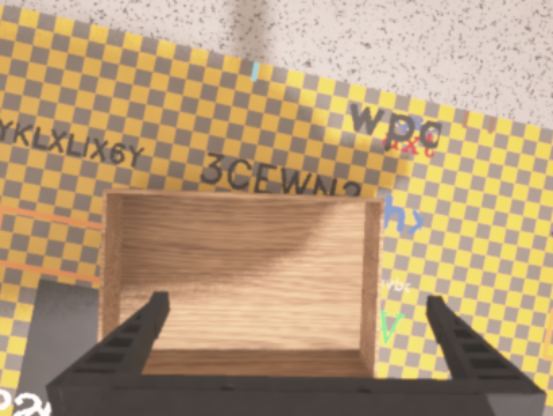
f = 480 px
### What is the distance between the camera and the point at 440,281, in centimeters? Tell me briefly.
Depth: 34.9cm.

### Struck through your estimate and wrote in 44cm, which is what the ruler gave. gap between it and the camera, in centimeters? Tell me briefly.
44cm from the camera.

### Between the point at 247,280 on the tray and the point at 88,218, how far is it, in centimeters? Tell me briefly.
Straight line: 14.5cm.

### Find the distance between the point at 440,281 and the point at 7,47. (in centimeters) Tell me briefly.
I get 42.6cm.

